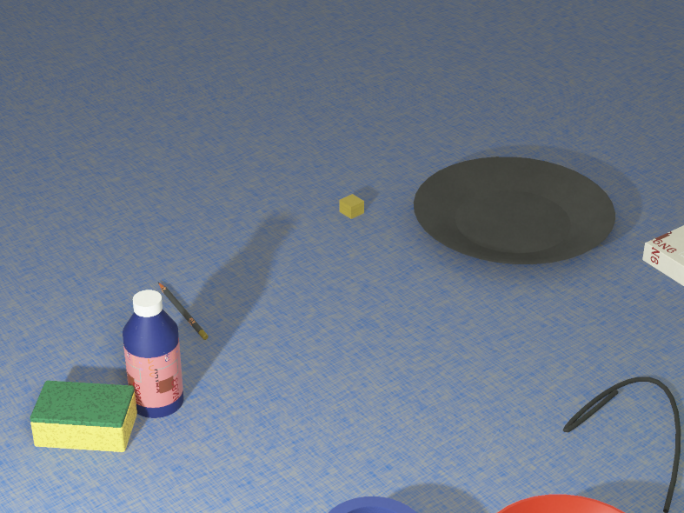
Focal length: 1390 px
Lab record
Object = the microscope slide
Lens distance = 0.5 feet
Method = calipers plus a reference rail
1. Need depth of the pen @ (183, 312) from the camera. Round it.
5 feet
